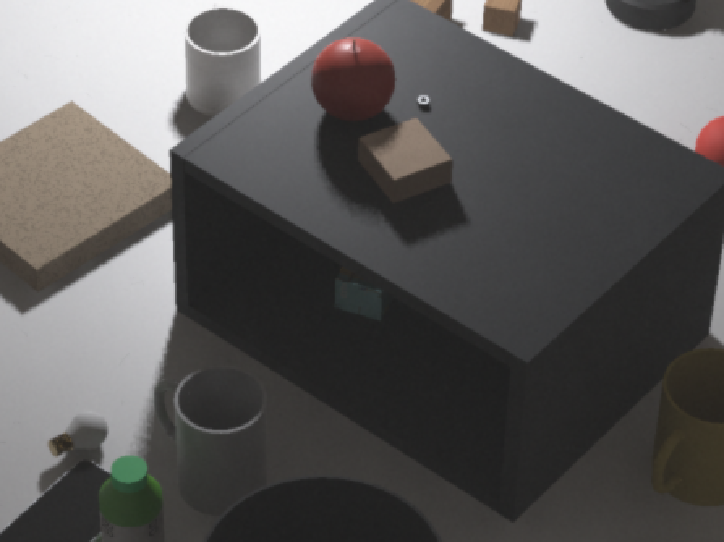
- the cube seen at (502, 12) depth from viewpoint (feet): 9
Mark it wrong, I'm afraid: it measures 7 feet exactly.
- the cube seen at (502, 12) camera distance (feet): 7
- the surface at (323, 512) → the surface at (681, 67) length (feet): 2
